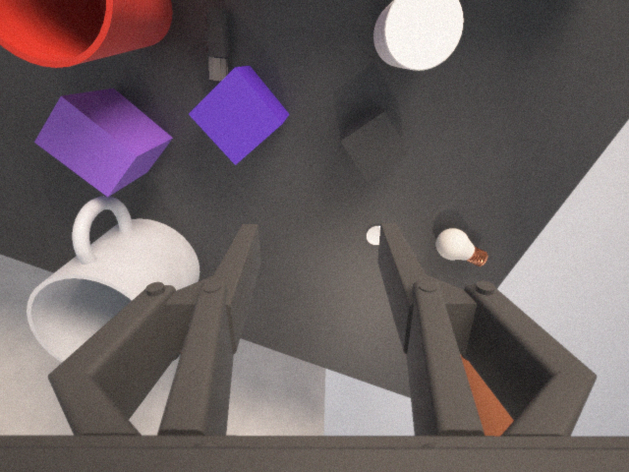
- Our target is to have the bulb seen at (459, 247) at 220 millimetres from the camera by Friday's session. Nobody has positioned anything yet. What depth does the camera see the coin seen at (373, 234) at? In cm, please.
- About 32 centimeters.
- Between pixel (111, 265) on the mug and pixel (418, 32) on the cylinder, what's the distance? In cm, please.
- About 24.3 centimeters.
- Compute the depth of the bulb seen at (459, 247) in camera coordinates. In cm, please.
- About 29.6 centimeters.
